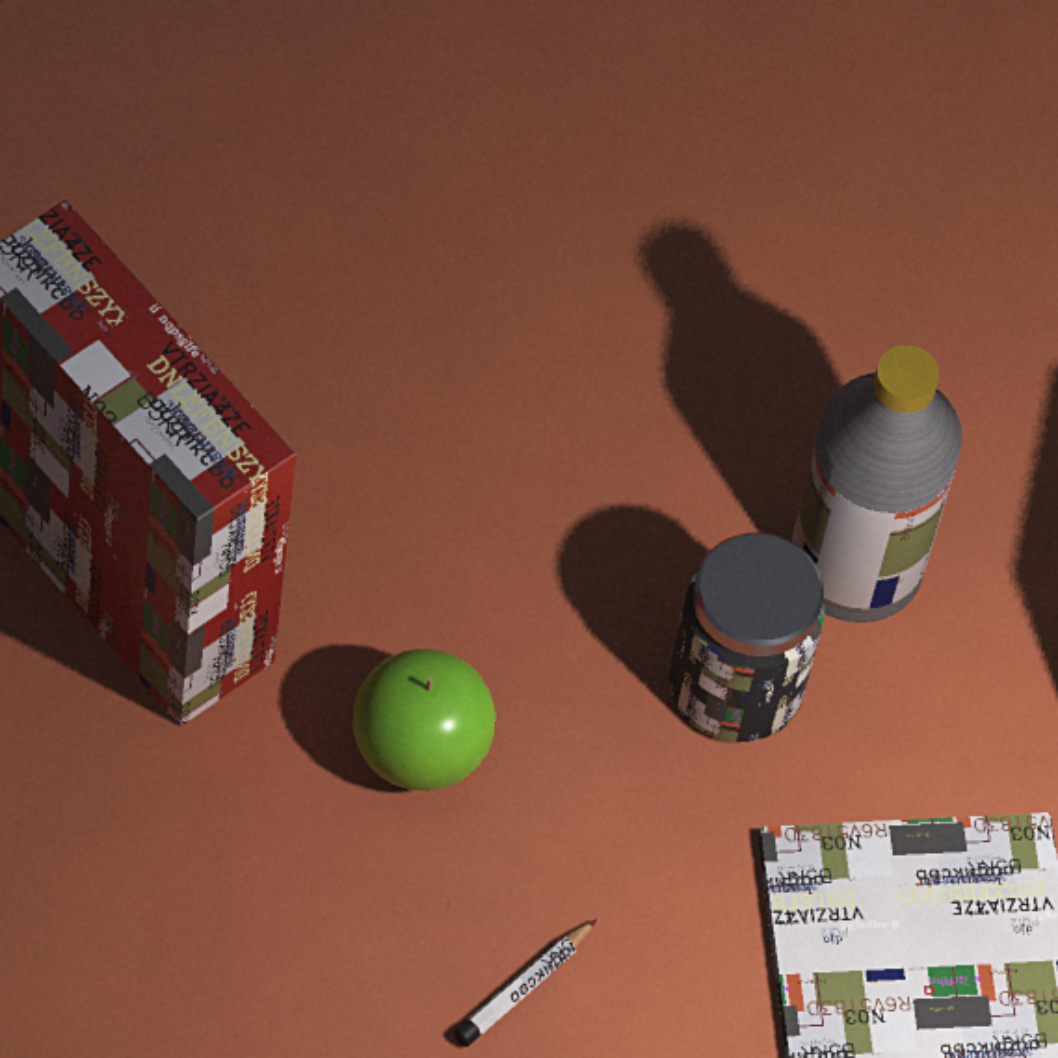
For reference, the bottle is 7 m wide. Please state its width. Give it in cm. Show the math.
7 m can't be right, so I'll go by the picture.
Distance from the camera: about 304.9 cm
Endpoints: (811, 465), (946, 501)
Span in the image = sqrt((946 - 811)^2 + (501 - 465)^2) = 140 px
Focal length: about 6240 px
Actual span = distance from the camera * span in the image / focal length = 304.9 * 140 / 6240 = 6.8 cm
